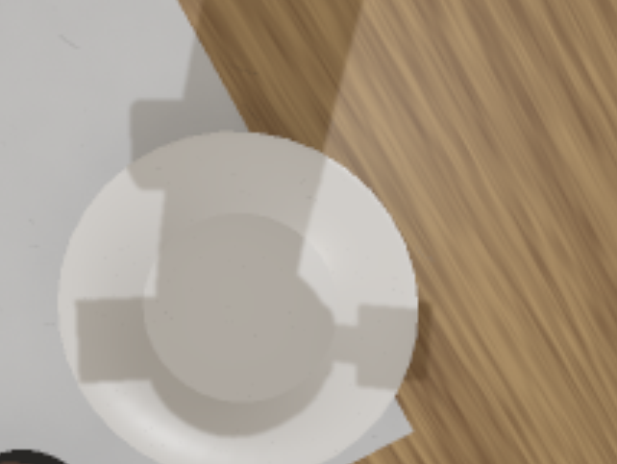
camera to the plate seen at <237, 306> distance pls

Estimated at 32.4 centimetres.

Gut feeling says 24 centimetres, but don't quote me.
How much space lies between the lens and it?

About 32.4 centimetres from the camera.

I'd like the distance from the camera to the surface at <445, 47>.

Estimated at 31.7 centimetres.

